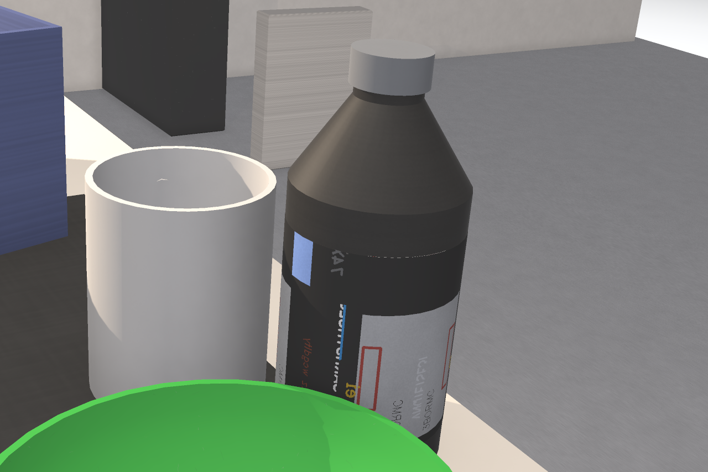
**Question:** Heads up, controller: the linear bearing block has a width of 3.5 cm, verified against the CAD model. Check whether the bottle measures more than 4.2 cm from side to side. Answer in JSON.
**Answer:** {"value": true}

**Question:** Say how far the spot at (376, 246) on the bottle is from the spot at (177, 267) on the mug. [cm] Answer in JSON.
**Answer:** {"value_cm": 8.5}

